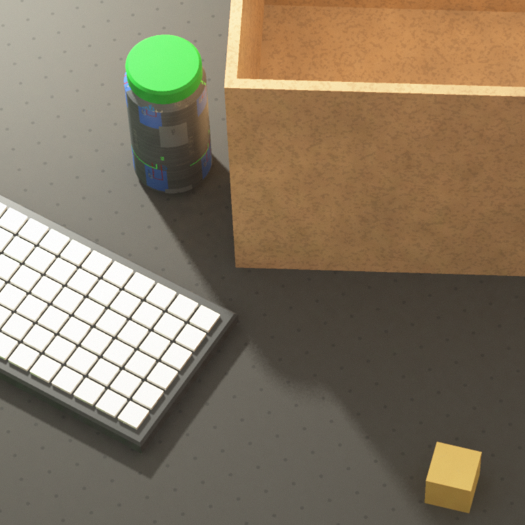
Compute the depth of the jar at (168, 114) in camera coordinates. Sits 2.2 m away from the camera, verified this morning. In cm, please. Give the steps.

Distance = 220.0 cm (your figure)
No estimate is needed, so the answer is 220.0 cm.
